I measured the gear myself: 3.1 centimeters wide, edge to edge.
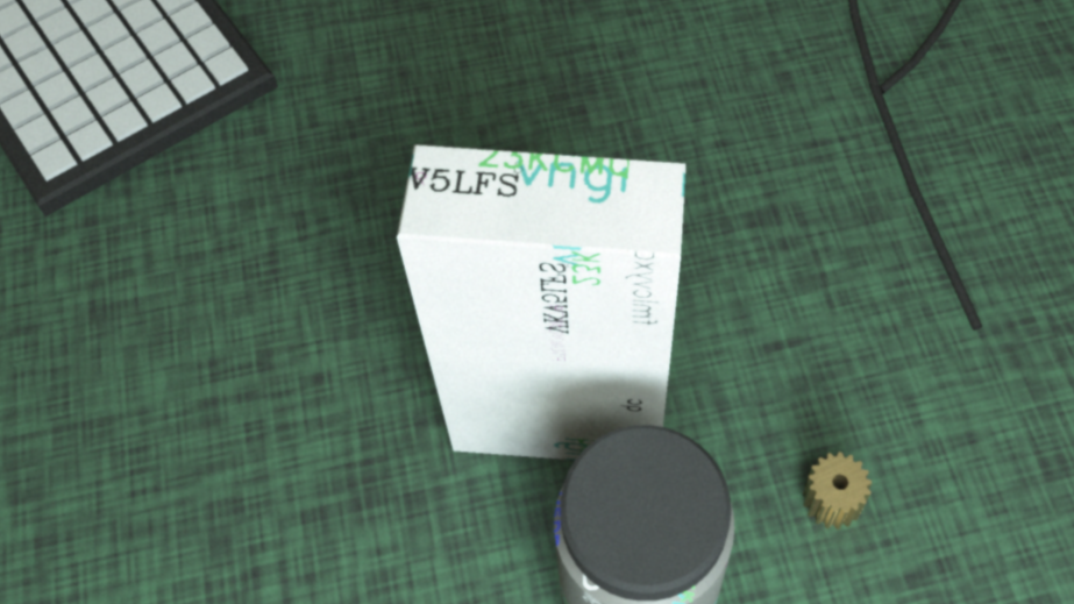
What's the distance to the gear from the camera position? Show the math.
Real span = 3.1 cm (as stated)
Edge pixels: (808, 480), (865, 502)
Apparent span = √((865 - 808)² + (502 - 480)²) = 61 px
Focal length ≈ 1330 px
Distance = focal length × real span / apparent span = 1330 × 3.1 / 61 = 67.6 cm
